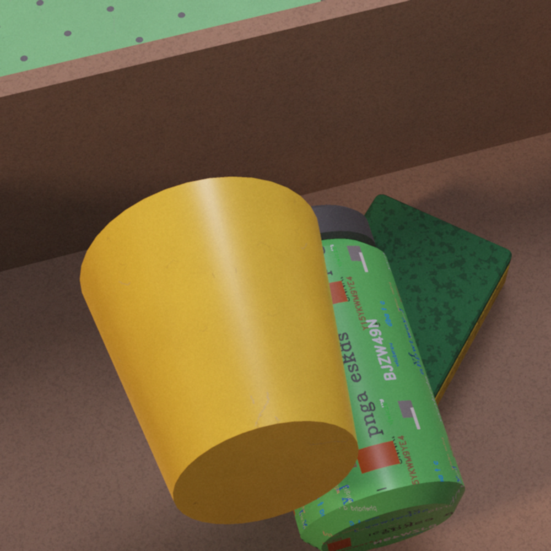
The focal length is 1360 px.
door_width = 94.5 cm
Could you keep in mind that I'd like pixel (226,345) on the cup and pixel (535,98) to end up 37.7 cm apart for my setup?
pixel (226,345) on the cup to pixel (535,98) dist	26.1 cm
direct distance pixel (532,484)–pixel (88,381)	19.1 cm
